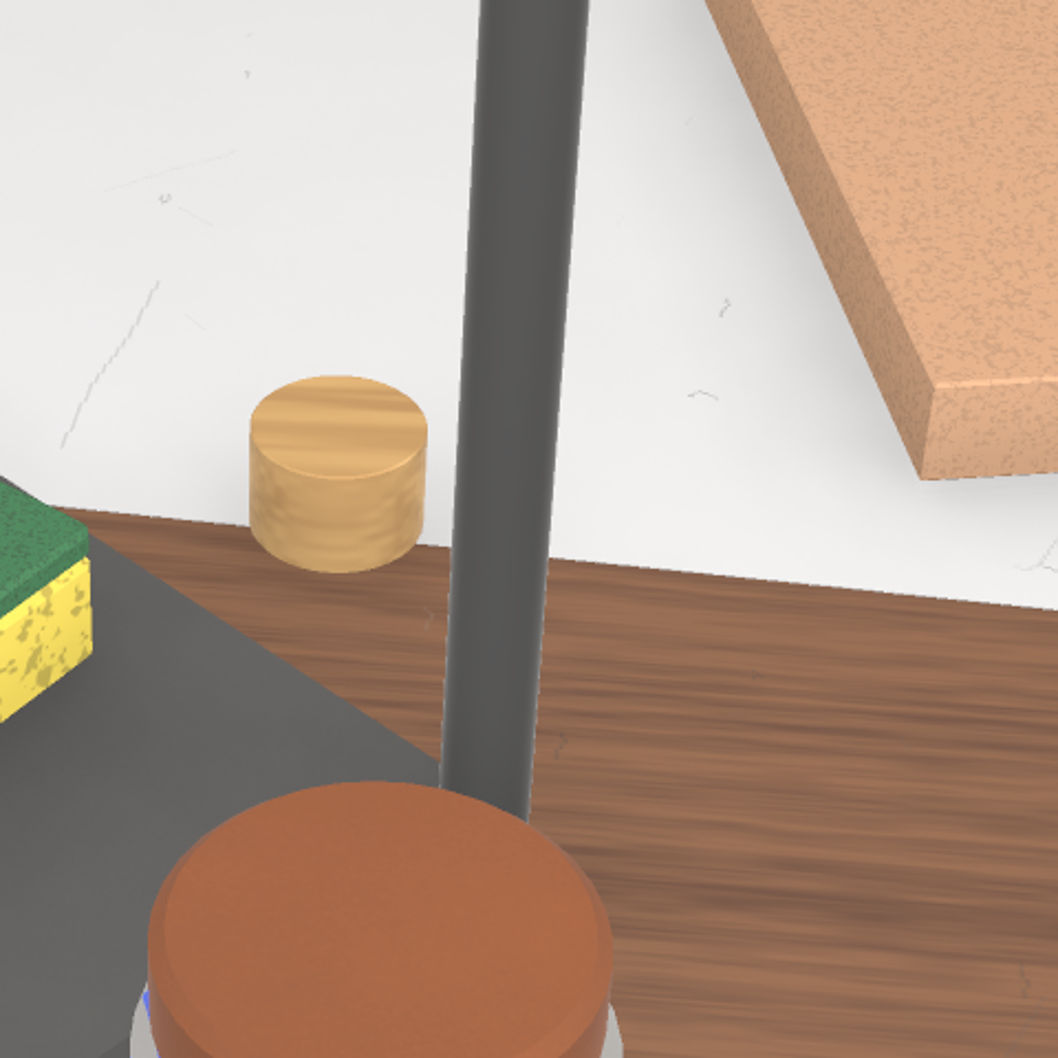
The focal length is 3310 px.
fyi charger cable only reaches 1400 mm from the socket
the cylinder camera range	615 mm
